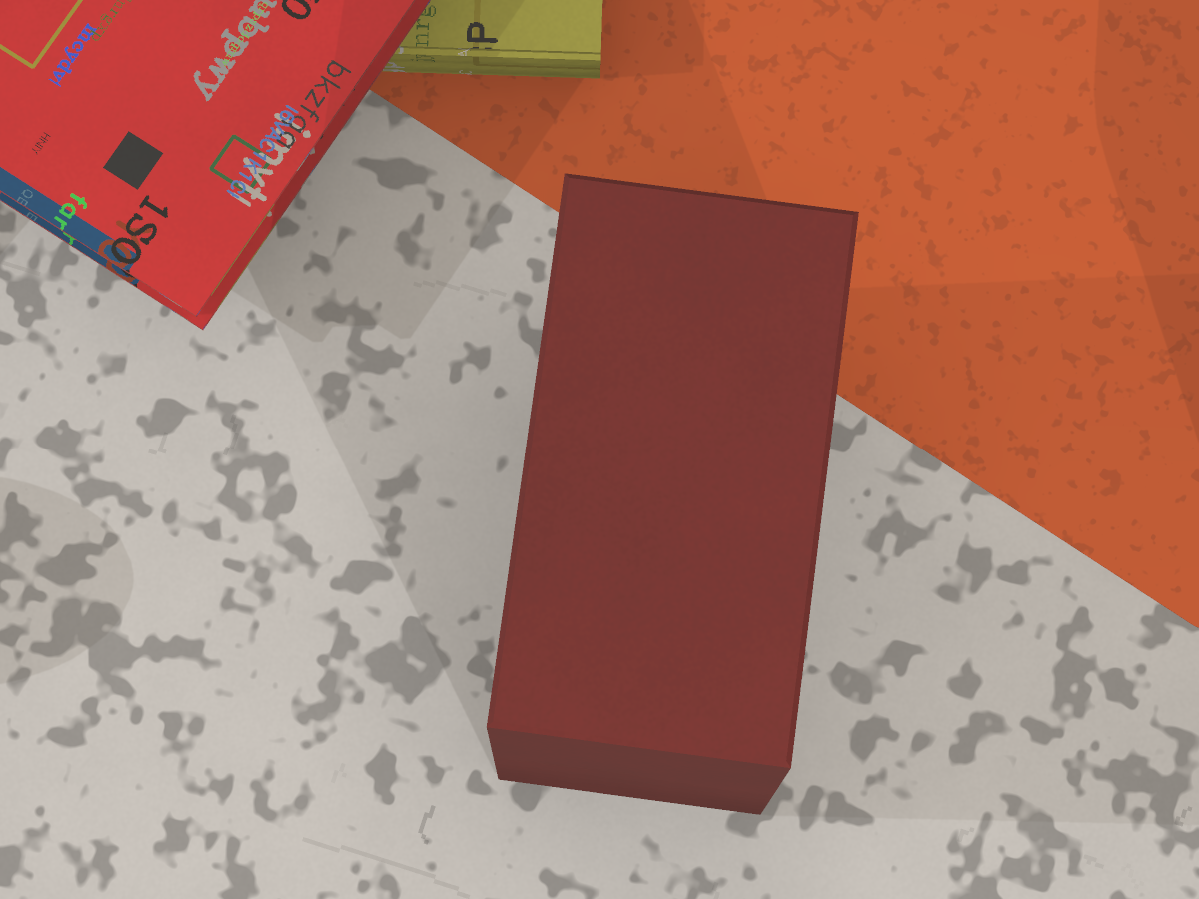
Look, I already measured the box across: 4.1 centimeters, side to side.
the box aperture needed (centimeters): 4.1
